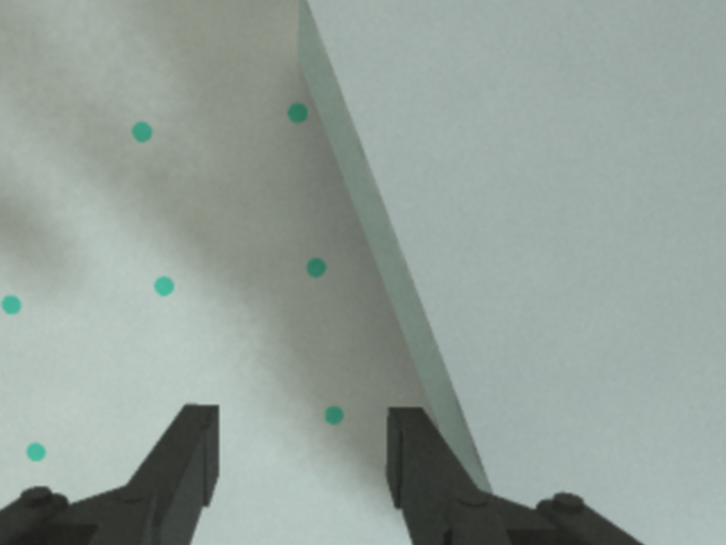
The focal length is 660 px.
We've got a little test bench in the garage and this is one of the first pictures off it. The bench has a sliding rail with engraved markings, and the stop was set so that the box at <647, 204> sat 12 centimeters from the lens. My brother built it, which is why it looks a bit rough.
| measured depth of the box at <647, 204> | 12 centimeters |
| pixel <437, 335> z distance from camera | 12 centimeters |
